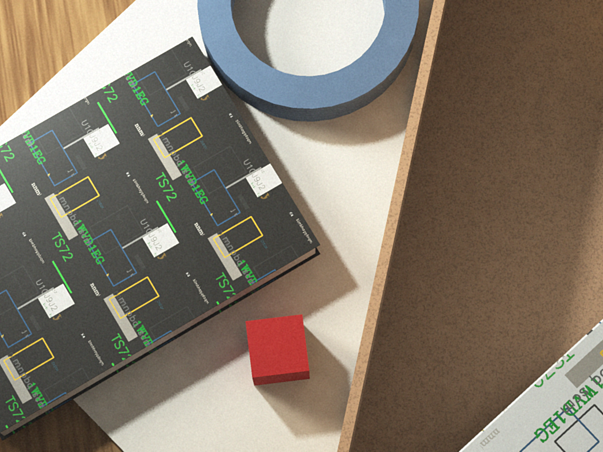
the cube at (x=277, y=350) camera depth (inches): 38.9
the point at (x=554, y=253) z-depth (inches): 40.2
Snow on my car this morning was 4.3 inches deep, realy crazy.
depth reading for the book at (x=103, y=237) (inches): 39.5
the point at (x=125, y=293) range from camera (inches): 39.3
